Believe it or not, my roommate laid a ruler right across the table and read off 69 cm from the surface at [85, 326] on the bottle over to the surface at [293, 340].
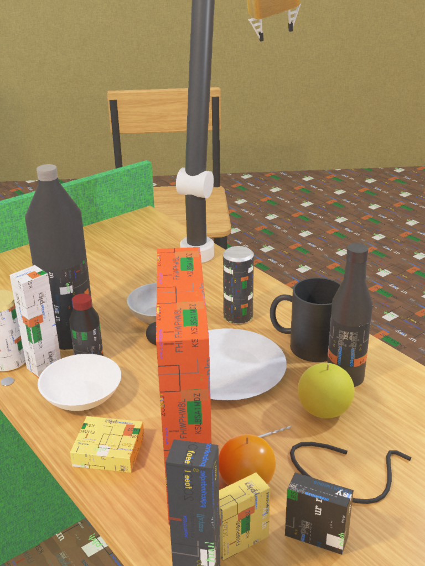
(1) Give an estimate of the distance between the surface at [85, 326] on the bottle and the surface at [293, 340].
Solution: The answer is 69 cm.
